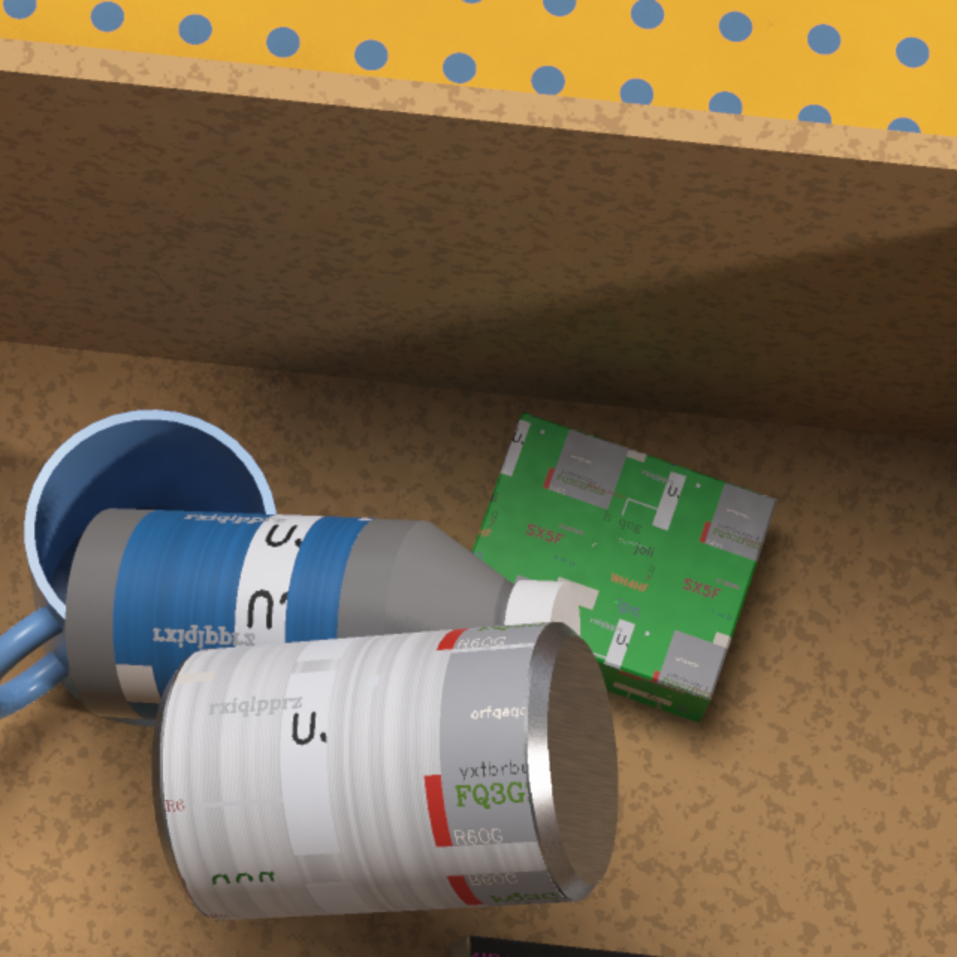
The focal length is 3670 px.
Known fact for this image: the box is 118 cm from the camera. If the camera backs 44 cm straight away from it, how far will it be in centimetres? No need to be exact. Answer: 162 cm
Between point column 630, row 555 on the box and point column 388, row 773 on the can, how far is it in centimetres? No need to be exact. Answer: 25 cm
